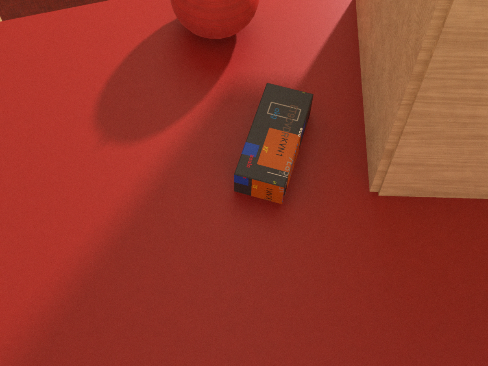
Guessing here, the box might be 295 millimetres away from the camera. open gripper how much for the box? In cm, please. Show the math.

Depth ≈ 55.5 cm
Edge pixels: (248, 134), (298, 150)
Apparent span = √((298 - 248)² + (150 - 134)²) = 52 px
Focal length ≈ 670 px
Real span = depth · apparent span / focal length = 55.5 · 52 / 670 = 4.3 cm
